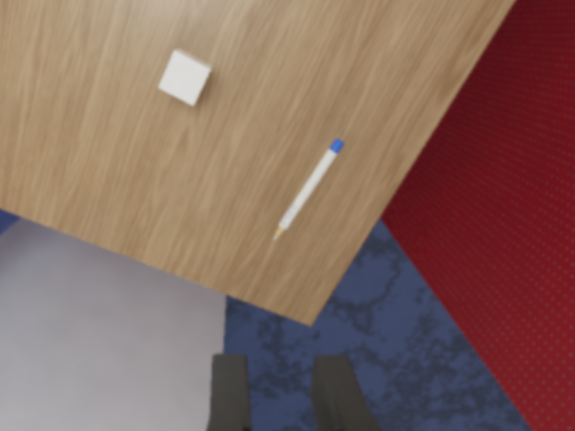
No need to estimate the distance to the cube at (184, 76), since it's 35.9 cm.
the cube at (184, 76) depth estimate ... 35.9 cm
